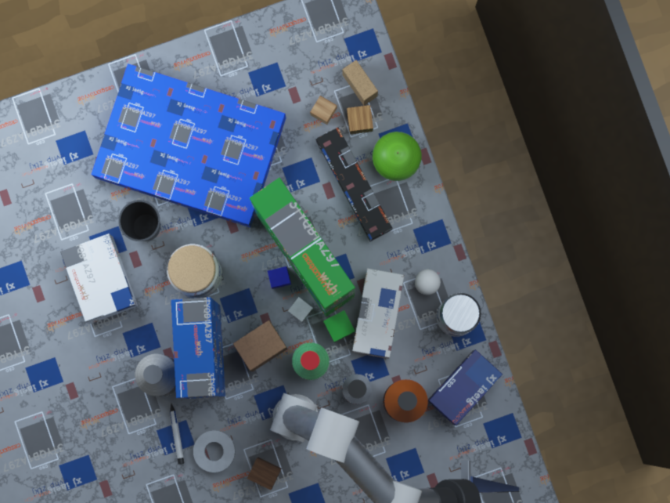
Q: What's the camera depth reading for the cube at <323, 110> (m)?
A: 3.1 m
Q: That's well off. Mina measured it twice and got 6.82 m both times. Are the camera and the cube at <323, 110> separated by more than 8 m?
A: nope
